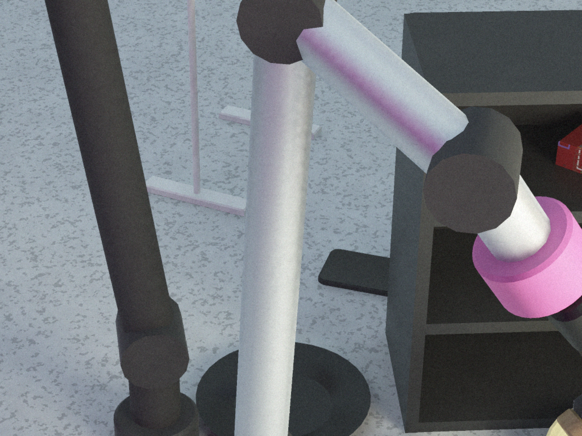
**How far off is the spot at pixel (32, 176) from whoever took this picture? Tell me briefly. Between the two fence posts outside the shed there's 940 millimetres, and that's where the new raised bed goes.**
I'd say 1949 millimetres.

